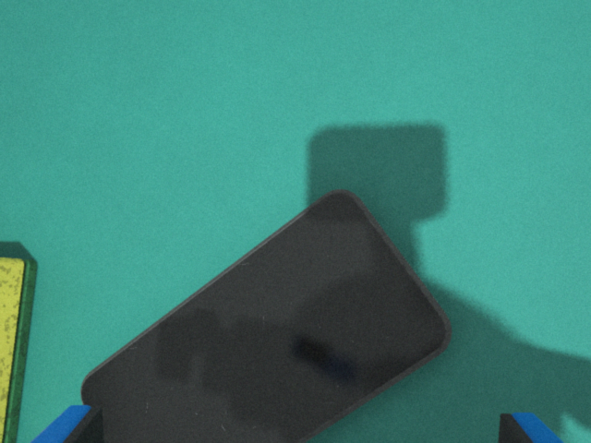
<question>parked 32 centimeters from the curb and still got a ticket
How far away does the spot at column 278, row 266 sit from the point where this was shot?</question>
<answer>approx. 17.1 centimeters</answer>
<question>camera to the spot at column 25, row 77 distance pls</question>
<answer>approx. 23.6 centimeters</answer>
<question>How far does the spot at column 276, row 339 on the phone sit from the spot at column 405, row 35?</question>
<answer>approx. 12.7 centimeters</answer>
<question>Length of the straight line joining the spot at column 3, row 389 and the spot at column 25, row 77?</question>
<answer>approx. 15.4 centimeters</answer>
